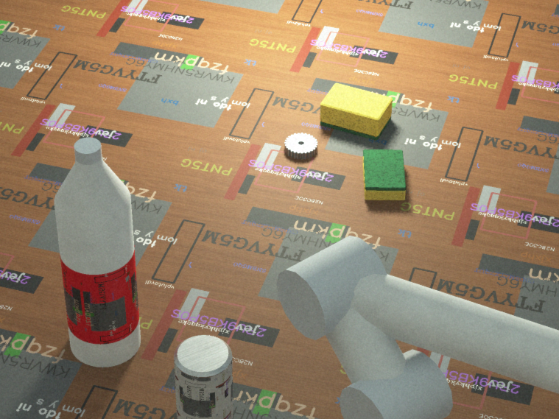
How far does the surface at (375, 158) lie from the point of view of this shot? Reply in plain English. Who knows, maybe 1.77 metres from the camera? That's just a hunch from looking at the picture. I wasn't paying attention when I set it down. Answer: The surface at (375, 158) has a depth from the camera of 2.12 metres.
